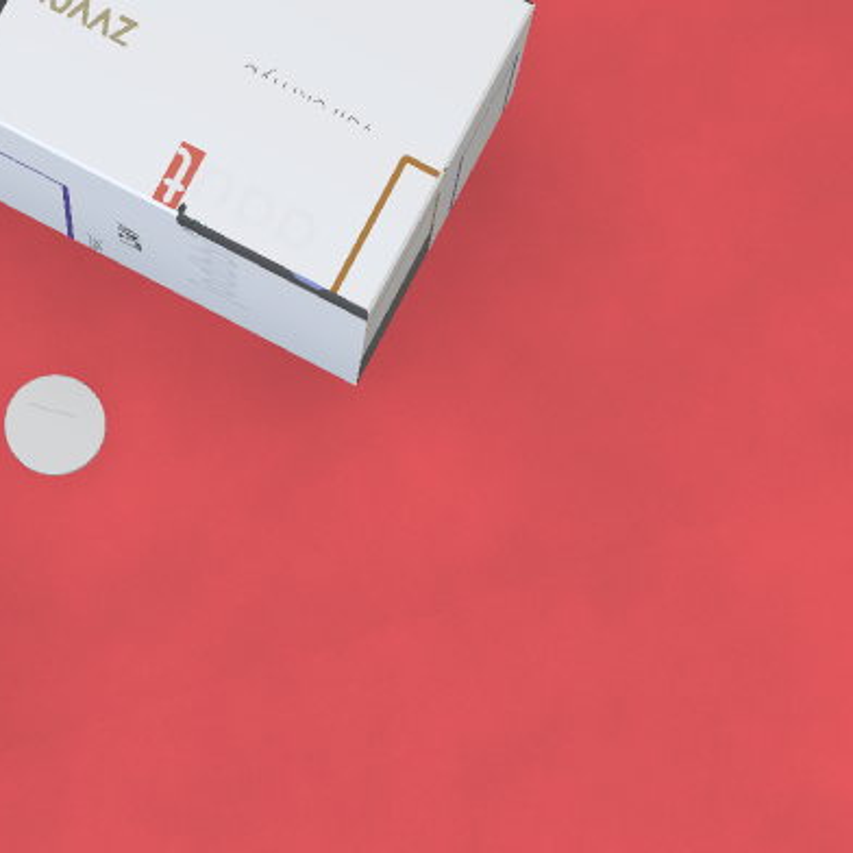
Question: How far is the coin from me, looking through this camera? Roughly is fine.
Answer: 104 cm

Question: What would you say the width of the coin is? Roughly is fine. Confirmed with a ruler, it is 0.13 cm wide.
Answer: 0.13 cm can't be right. It looks like about 2 cm.

